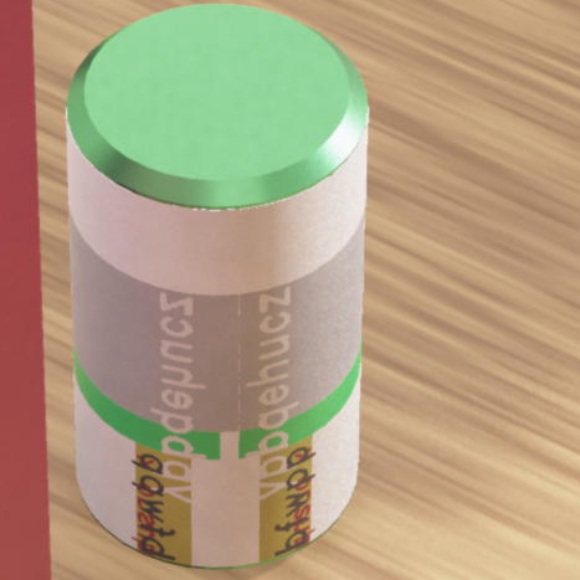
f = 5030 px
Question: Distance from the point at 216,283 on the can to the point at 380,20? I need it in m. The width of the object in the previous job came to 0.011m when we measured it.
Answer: 0.224m

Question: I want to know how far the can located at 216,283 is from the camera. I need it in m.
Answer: 1.094m

